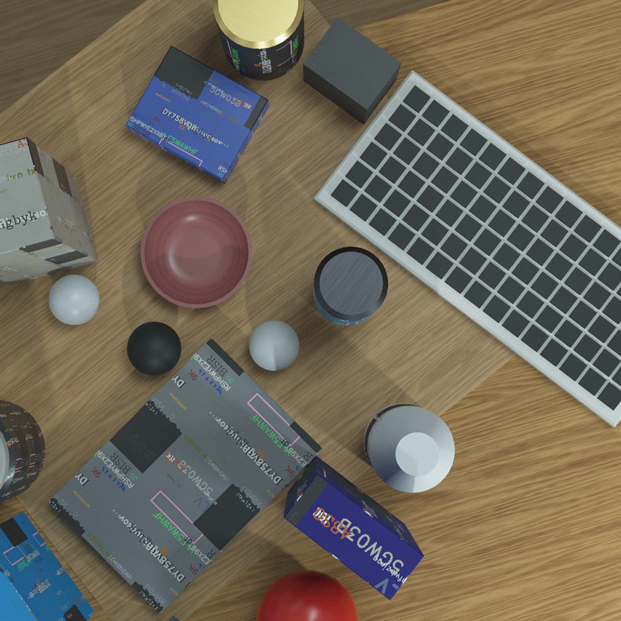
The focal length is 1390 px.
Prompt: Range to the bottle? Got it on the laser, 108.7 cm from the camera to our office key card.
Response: 95.7 cm

